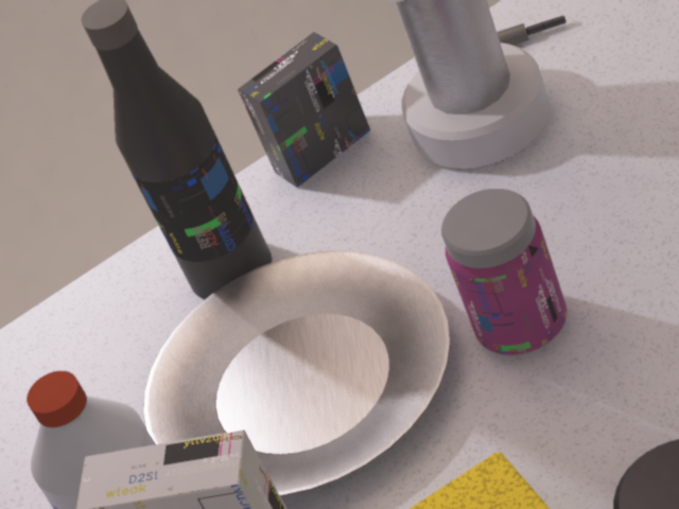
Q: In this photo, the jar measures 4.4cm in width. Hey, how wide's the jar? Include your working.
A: Actual span: about 4.4 cm, as given
Answer: 4.4 cm
